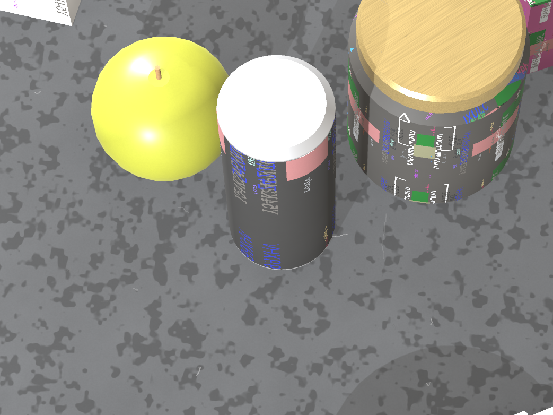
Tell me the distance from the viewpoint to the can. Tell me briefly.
Roughly 884 mm.
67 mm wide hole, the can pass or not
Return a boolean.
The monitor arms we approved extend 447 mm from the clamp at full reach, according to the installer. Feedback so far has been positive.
True.
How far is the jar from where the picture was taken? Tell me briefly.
The camera is 920 mm from the jar.
